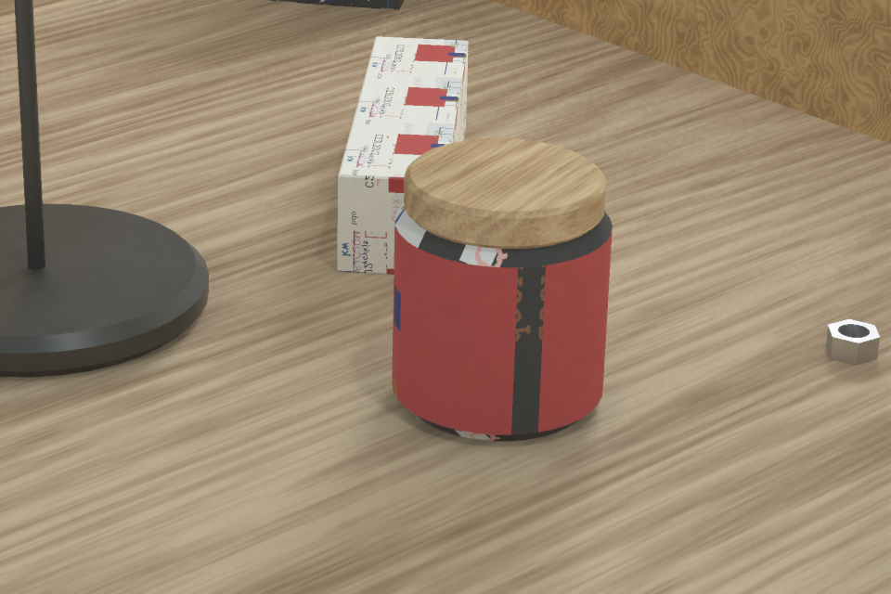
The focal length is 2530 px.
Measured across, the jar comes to 8 centimetres.
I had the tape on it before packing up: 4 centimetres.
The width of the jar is 4 centimetres.
